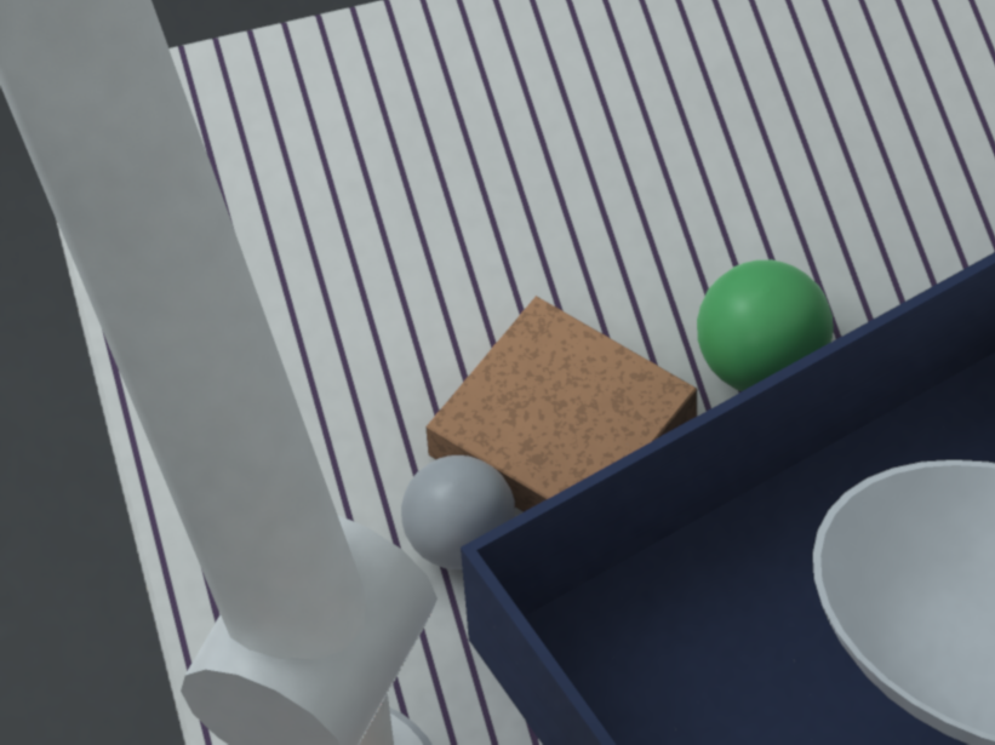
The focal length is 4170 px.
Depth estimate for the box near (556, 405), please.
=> Approx. 172 cm.
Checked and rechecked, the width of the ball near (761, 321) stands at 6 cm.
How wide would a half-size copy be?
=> 3 cm.
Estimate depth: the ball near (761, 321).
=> Approx. 186 cm.
